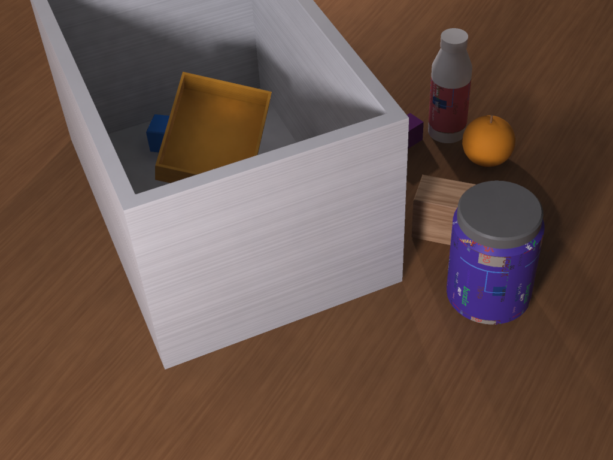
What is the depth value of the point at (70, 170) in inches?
44.9 inches.
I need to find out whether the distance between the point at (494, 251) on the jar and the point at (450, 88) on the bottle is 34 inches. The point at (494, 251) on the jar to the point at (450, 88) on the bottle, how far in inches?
10.9 inches.
